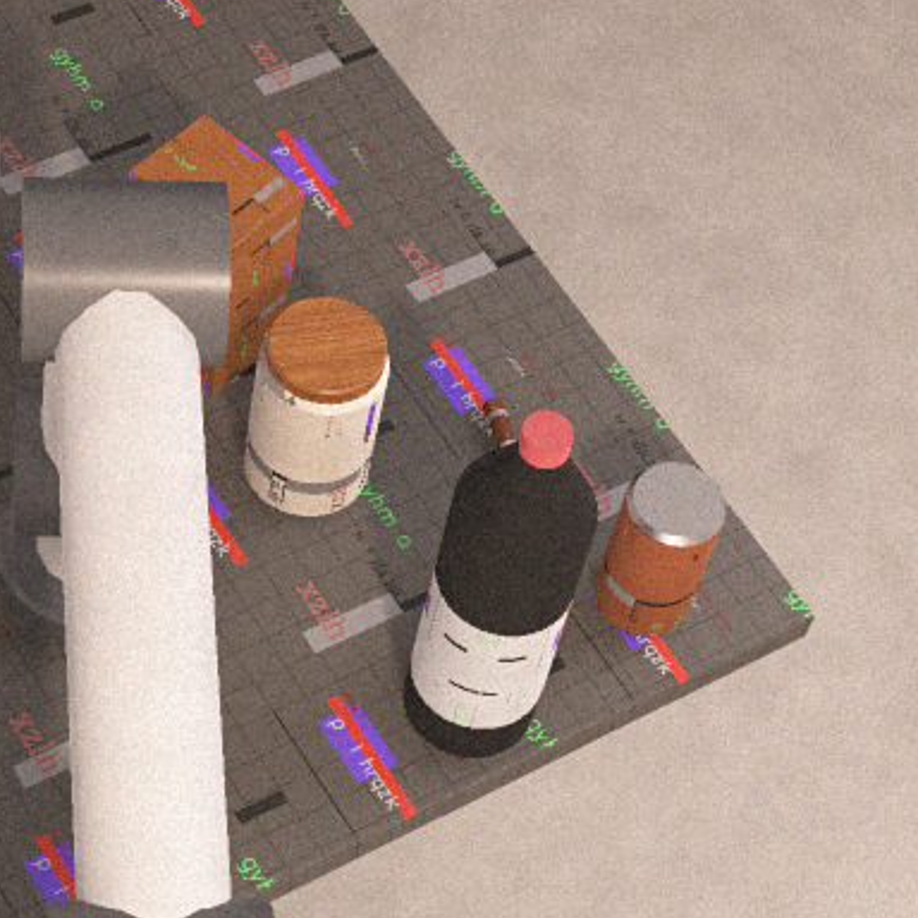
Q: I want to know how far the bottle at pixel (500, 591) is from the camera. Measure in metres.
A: 1.75 metres
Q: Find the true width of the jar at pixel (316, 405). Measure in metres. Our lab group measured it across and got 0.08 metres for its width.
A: 0.08 metres
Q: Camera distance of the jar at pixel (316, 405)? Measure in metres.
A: 1.82 metres
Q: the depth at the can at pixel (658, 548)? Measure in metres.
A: 1.81 metres
